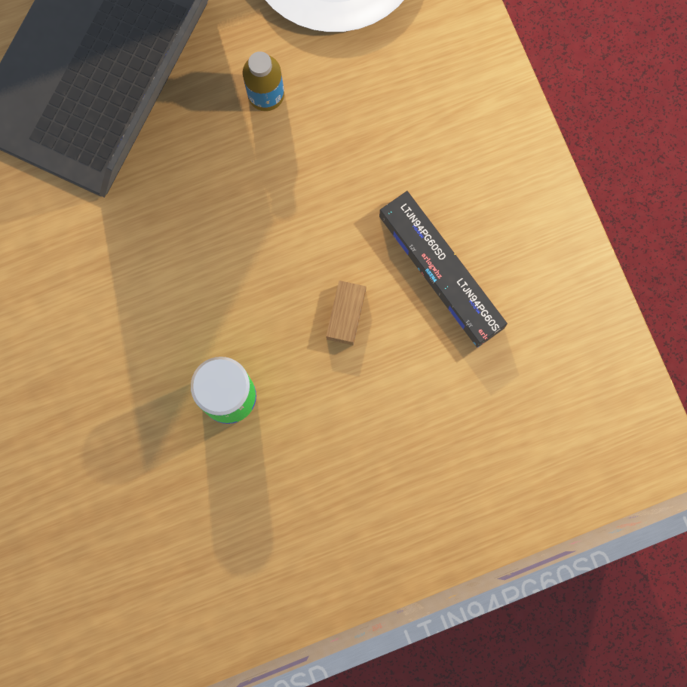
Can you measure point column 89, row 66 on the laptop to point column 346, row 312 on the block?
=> 0.5 m
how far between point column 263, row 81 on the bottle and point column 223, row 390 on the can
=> Estimated: 0.42 m.
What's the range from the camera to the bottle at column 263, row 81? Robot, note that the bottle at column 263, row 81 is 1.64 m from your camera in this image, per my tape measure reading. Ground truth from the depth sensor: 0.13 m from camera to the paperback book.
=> The depth is 1.64 m.
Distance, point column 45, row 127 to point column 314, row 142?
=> Straight line: 0.37 m.
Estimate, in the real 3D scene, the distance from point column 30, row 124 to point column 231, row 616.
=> 0.72 m
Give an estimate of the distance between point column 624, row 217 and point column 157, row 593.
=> 1.27 m
